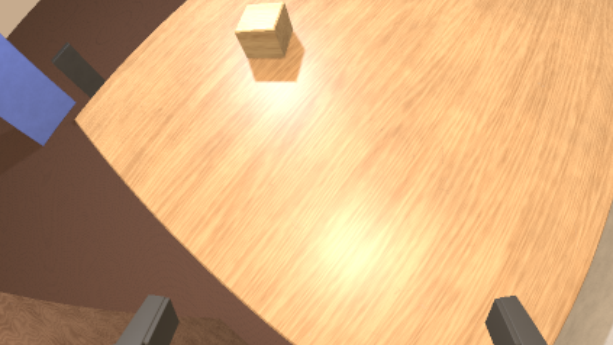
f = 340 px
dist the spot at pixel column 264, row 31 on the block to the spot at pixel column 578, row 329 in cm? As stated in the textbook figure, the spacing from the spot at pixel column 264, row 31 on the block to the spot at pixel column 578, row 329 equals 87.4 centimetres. 87.4 centimetres
